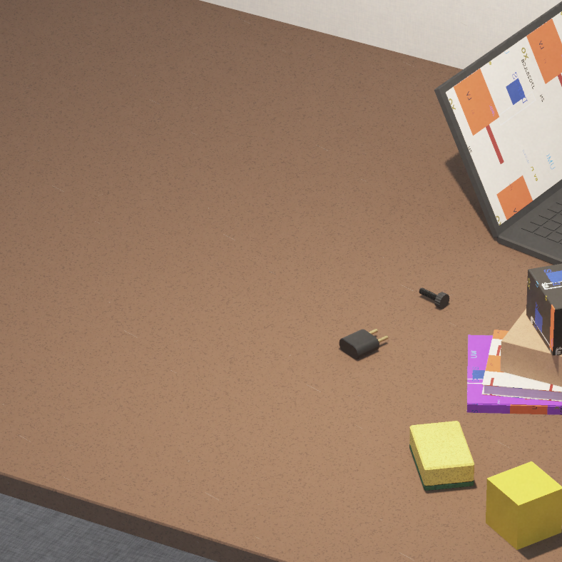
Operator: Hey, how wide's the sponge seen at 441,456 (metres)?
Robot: 0.06 metres
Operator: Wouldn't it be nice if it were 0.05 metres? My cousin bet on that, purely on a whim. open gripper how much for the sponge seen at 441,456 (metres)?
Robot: 0.06 metres
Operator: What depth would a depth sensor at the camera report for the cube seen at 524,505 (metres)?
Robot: 4.59 metres
